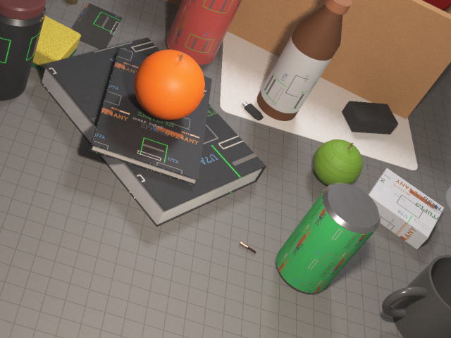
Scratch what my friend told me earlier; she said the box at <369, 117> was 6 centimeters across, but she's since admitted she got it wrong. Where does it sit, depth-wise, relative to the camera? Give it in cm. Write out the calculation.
Physical size: about 4.5 cm
Endpoints: (368, 133), (370, 102)
Size in pixels = sqrt((370 - 368)^2 + (133 - 102)^2) = 31 px
Focal length: about 770 px
Distance = focal length * physical size / size in pixels = 770 * 4.5 / 31 = 111.8 cm
